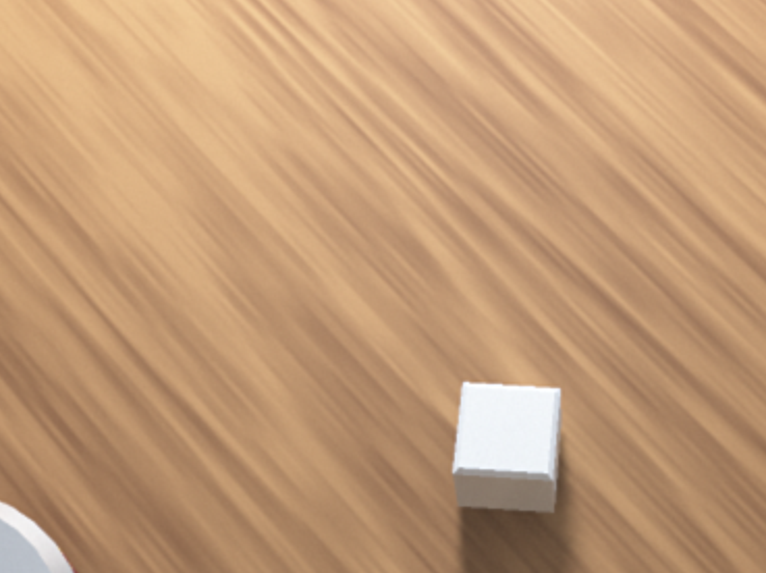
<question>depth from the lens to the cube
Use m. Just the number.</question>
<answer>0.444</answer>
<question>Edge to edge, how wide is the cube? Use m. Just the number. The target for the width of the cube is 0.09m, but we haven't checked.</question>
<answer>0.024</answer>
